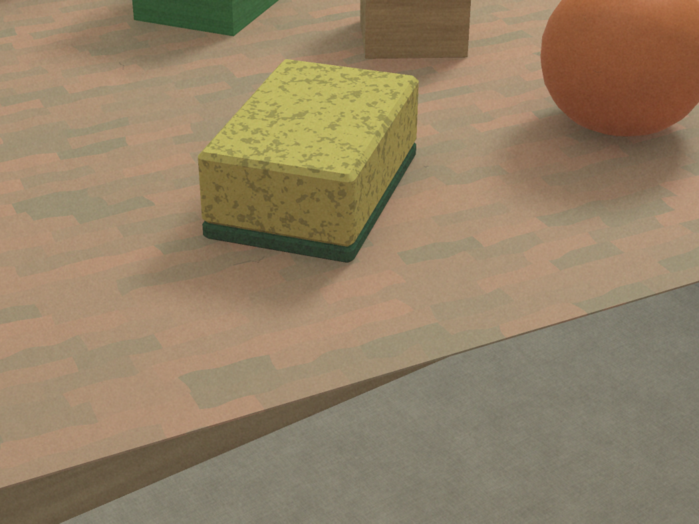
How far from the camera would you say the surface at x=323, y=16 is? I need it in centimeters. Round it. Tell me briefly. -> 63 centimeters, roughly.
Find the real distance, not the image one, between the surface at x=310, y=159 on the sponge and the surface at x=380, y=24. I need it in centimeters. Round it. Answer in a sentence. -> I'd say 17 centimeters.
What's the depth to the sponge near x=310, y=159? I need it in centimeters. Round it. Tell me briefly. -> About 43 centimeters.
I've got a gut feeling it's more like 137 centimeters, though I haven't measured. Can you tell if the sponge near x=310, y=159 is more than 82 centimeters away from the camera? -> no
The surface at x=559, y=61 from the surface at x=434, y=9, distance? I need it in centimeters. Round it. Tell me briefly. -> About 10 centimeters apart.
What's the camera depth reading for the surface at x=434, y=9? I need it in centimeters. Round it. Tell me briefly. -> Estimated at 58 centimeters.
